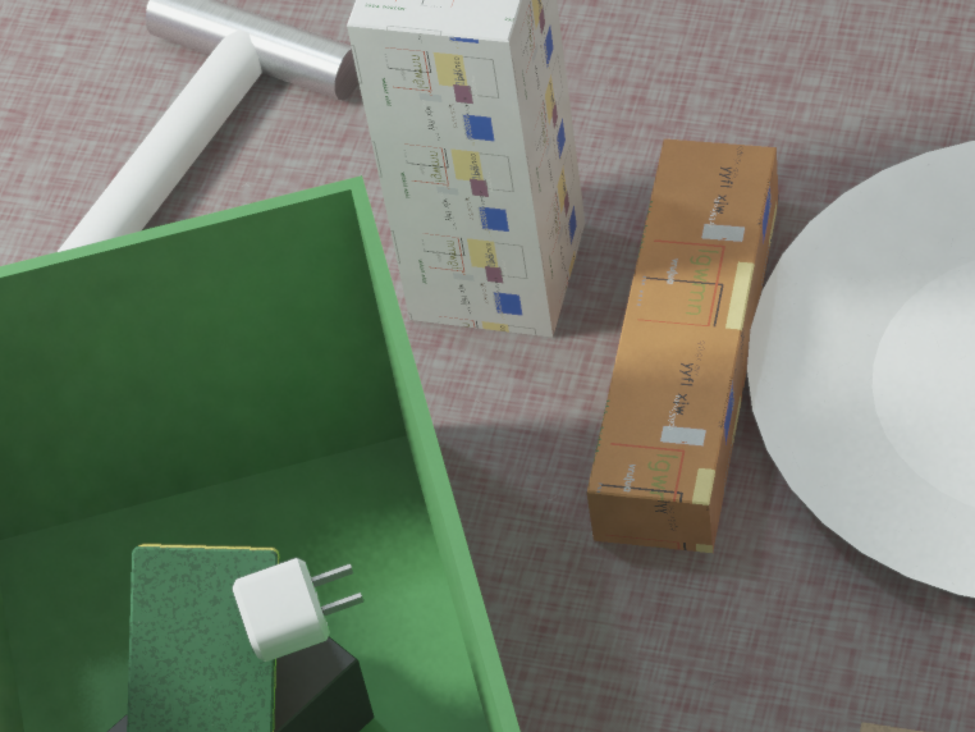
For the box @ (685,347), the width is 5.6 centimetres.
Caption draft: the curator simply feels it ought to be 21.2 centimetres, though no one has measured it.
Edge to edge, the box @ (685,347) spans 5.6 centimetres.
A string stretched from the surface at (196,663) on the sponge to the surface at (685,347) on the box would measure 27.4 centimetres.
